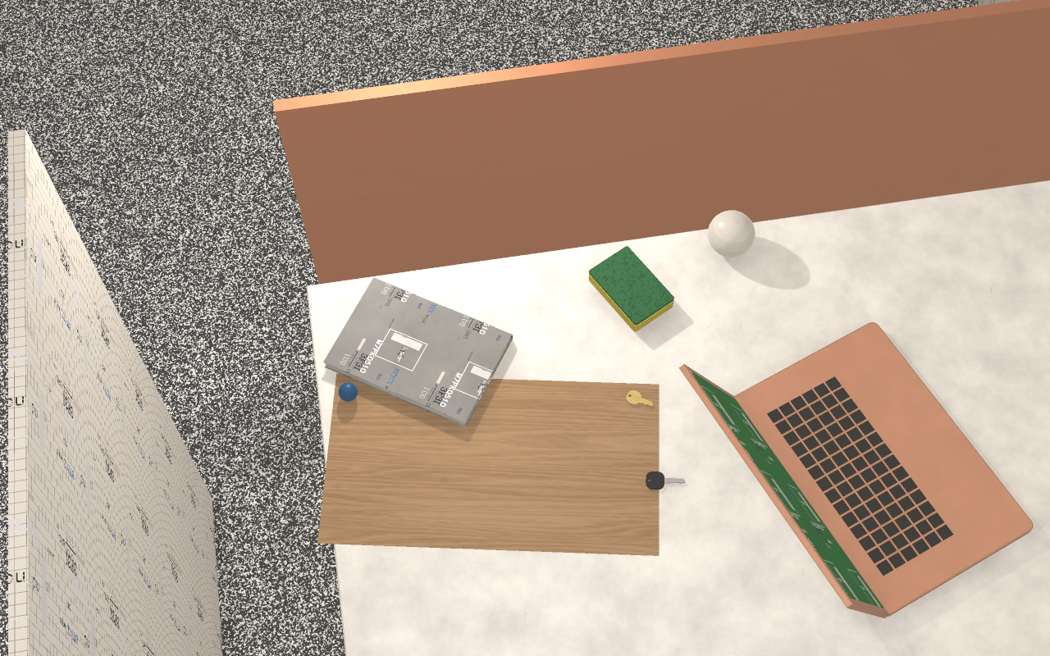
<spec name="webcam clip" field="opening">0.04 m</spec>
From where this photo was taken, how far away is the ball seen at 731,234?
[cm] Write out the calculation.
True size ≈ 6.5 cm
Endpoints: (714, 250), (747, 217)
Size in the image = √((747 - 714)² + (250 - 217)²) = 47 px
Focal length ≈ 1540 px
Depth = focal length × true size / size in the image = 1540 × 6.5 / 47 = 213.0 cm
